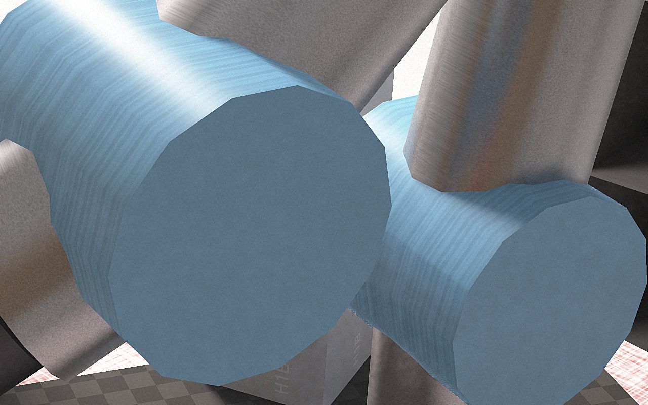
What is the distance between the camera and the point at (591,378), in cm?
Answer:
78.9 centimetres
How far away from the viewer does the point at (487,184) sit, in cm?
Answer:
74.3 centimetres
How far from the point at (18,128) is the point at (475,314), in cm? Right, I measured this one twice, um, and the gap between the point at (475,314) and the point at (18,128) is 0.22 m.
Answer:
22 centimetres
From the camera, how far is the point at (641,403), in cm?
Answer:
102 centimetres
